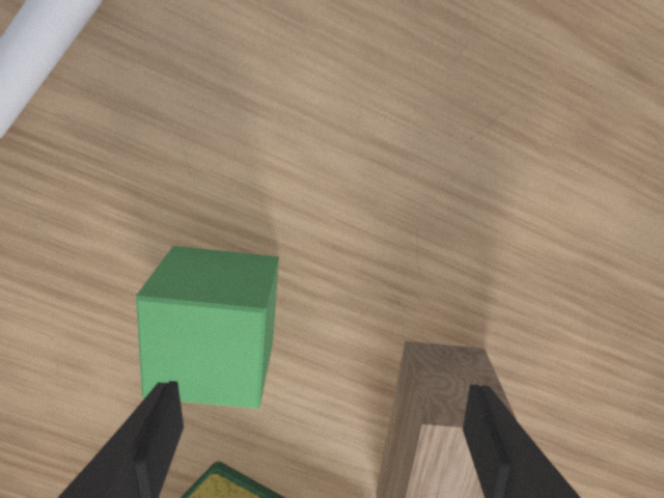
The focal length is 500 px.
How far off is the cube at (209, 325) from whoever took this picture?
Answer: The range from the camera to the cube at (209, 325) is 15 centimetres.
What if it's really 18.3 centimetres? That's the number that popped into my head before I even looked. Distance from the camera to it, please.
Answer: The cube at (209, 325) has a depth from the camera of 15 centimetres.
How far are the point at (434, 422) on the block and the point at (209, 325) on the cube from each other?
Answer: The Euclidean distance from the point at (434, 422) on the block to the point at (209, 325) on the cube measures 7.7 centimetres.
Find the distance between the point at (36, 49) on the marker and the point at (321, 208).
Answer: A straight line from the point at (36, 49) on the marker to the point at (321, 208) would be 9.7 centimetres long.
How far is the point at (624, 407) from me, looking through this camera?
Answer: The point at (624, 407) sits 21 centimetres from the camera.
